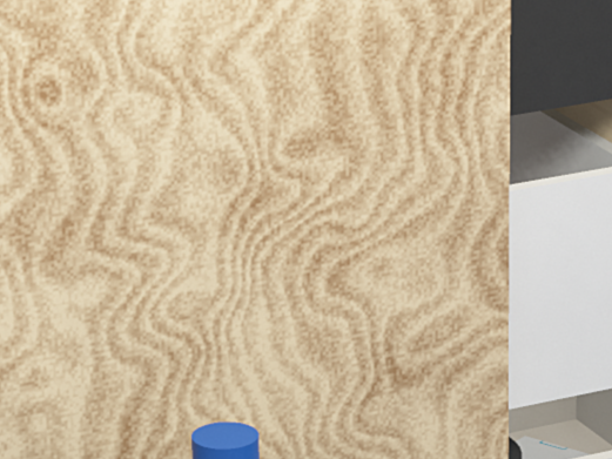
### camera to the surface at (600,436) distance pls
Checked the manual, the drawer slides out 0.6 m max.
approximately 2.1 m

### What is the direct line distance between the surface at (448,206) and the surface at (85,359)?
approximately 0.19 m

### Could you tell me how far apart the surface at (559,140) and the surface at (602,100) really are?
approximately 0.09 m

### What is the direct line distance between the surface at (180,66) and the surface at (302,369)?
approximately 0.17 m

